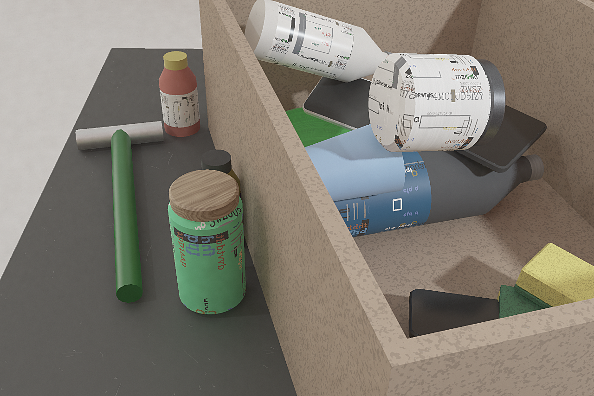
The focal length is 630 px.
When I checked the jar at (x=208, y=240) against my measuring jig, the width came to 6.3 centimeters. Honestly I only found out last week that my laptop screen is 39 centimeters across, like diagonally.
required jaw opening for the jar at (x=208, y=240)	6.3 centimeters
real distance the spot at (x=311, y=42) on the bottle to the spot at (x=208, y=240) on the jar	26.7 centimeters
